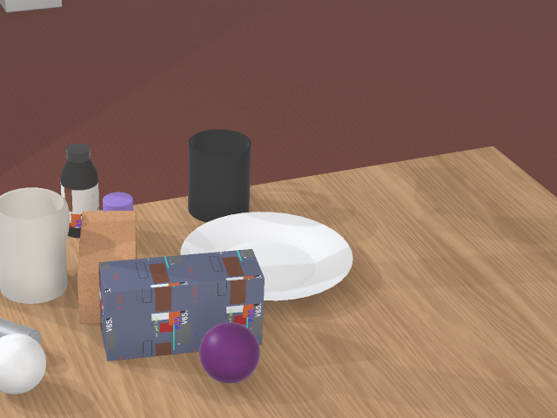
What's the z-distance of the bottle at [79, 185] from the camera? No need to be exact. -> 1.7 m.
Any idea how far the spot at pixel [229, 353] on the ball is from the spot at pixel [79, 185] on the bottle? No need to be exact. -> It comes to 0.4 m.
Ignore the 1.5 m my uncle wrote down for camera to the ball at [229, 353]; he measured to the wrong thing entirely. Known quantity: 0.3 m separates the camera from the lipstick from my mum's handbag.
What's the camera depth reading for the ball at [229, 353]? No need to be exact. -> Roughly 1.4 m.
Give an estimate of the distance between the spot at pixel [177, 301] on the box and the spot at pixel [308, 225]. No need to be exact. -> About 0.3 m.
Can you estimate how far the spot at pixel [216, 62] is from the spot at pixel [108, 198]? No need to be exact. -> The distance is about 2.5 m.
